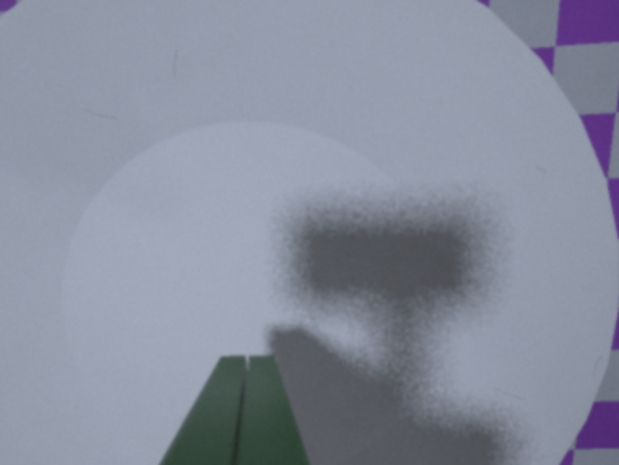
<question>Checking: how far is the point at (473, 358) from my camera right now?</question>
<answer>7 inches</answer>
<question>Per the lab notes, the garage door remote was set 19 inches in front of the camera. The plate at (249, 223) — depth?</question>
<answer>7 inches</answer>
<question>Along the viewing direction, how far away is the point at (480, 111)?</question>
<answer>6 inches</answer>
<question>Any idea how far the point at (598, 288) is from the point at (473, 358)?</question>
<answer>2 inches</answer>
